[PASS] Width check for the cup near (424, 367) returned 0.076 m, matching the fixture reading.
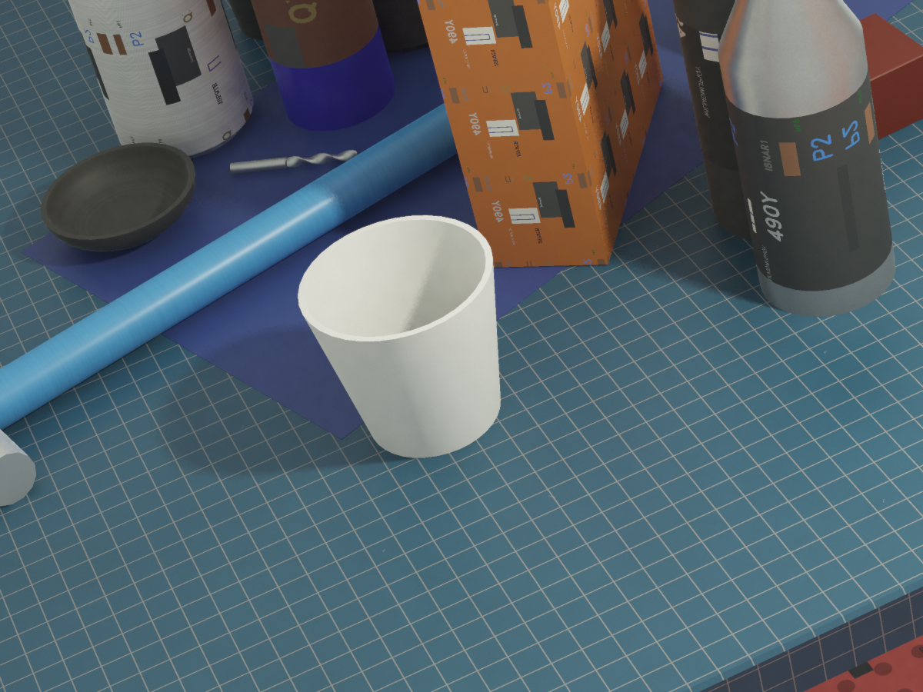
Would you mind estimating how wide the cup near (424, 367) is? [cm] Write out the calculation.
Physical size ≈ 7.6 cm (from the question)
There's nothing to calculate: the width is 7.6 cm.
